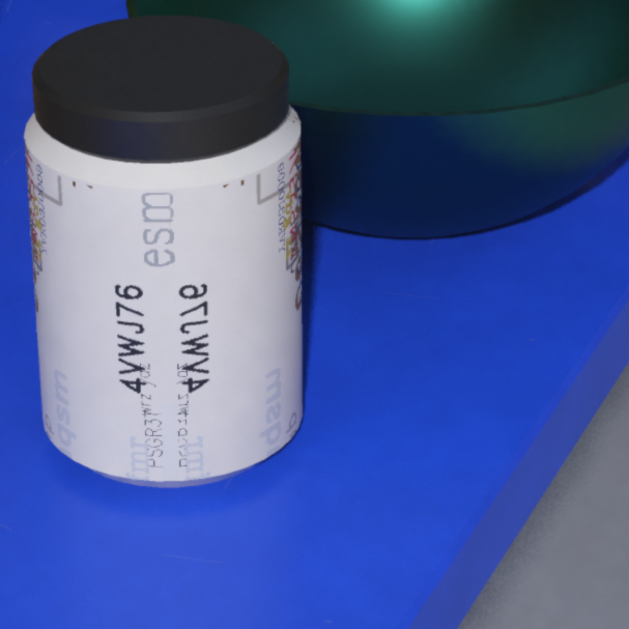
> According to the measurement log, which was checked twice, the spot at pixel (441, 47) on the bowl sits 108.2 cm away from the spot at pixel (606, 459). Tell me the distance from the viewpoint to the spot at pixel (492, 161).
67 cm
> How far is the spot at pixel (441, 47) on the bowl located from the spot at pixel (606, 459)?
108.2 cm
